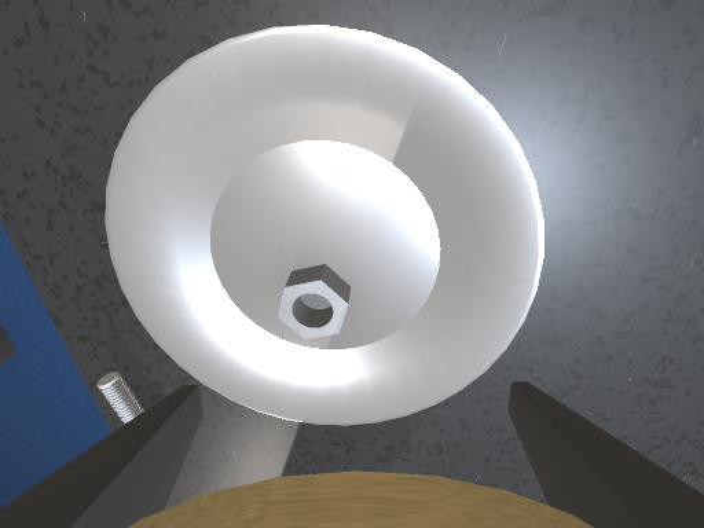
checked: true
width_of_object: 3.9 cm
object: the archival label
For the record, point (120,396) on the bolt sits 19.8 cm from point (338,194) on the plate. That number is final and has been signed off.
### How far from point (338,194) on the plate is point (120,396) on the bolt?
Straight line: 19.8 cm.

